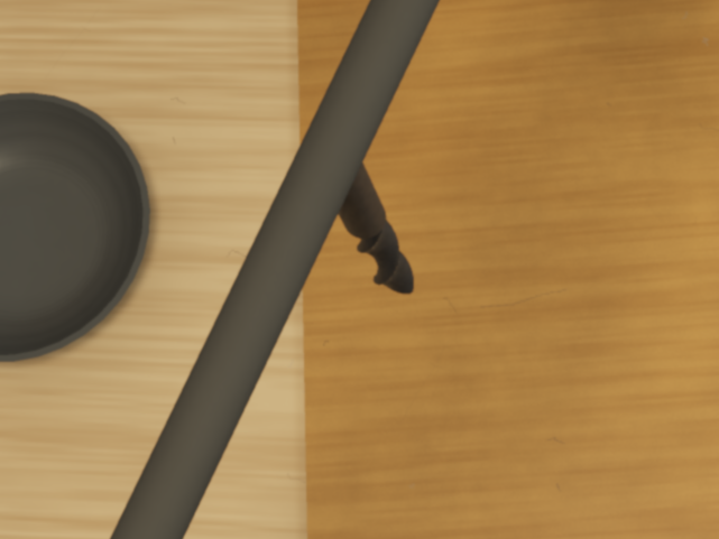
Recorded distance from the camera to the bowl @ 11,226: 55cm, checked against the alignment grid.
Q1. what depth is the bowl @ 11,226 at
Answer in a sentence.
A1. Measured from the camera, the bowl @ 11,226 is 55cm away.

